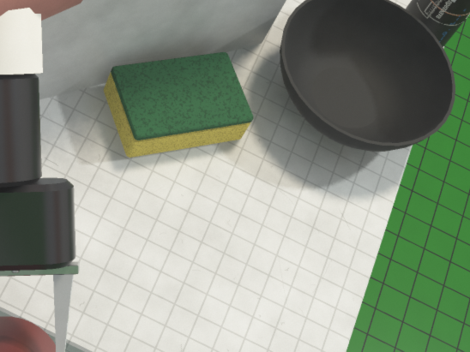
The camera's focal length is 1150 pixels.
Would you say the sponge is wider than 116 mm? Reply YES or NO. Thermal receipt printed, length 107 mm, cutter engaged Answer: NO
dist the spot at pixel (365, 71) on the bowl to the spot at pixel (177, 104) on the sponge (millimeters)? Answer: Around 218 mm
